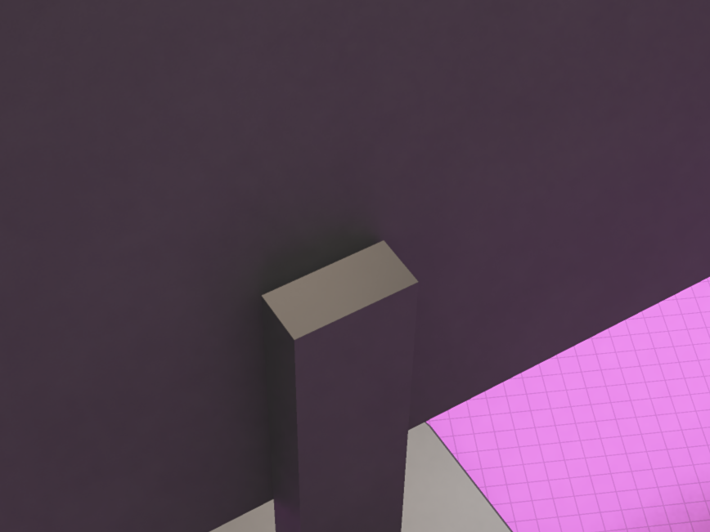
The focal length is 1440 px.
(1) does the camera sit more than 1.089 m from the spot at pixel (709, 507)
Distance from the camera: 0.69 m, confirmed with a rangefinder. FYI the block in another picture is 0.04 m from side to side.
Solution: No.
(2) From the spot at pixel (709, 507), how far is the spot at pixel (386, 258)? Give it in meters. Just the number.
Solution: 0.292
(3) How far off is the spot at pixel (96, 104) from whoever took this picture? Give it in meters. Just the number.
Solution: 0.373
